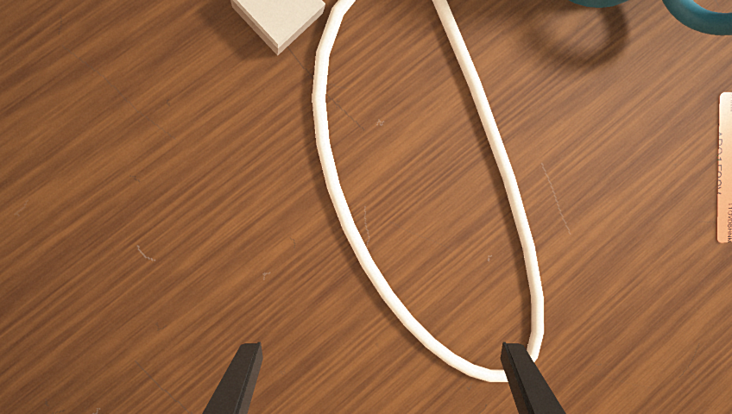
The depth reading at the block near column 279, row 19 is 20 centimeters.
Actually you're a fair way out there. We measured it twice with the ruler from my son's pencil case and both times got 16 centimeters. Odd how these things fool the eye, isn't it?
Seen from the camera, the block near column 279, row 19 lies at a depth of 16 centimeters.
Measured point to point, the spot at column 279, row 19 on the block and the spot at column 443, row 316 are 13 centimeters apart.
